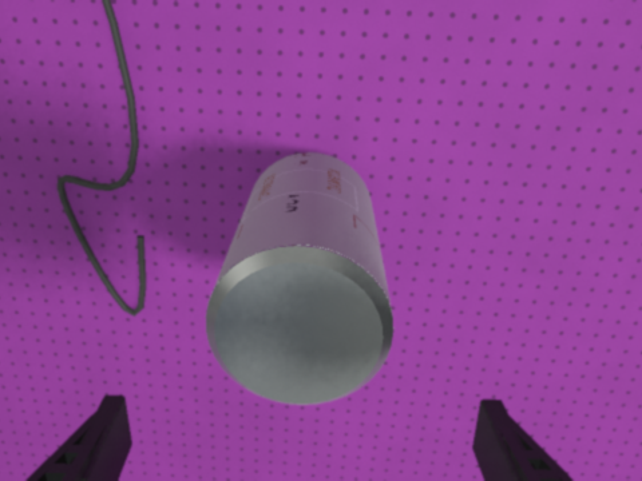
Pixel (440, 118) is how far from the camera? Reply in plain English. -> It's 10.9 inches away.
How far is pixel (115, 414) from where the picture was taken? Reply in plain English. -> I'd say 5.3 inches.
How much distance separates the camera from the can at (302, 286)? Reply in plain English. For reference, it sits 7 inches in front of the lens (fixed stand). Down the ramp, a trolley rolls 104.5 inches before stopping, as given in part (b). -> The stated value is 7 inches.
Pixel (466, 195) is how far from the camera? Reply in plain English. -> 11.5 inches.
